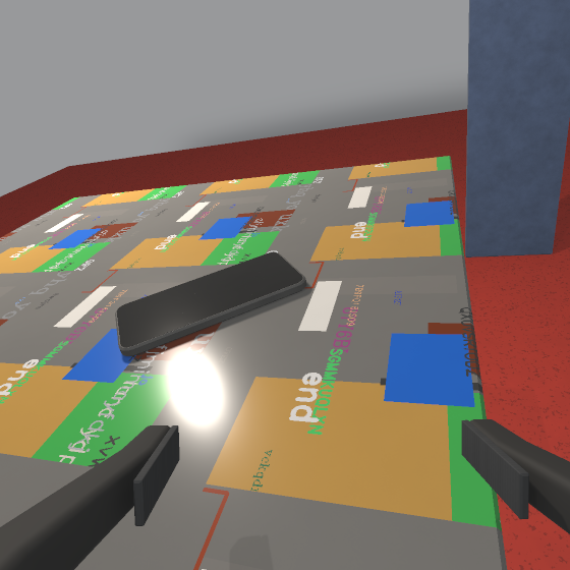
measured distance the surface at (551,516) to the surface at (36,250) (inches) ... 24
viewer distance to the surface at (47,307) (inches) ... 16.1
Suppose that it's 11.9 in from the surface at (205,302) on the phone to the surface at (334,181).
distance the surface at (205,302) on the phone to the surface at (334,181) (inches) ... 11.9
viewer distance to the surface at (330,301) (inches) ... 12.7
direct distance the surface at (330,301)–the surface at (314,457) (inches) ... 5.4
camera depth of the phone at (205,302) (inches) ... 13.4
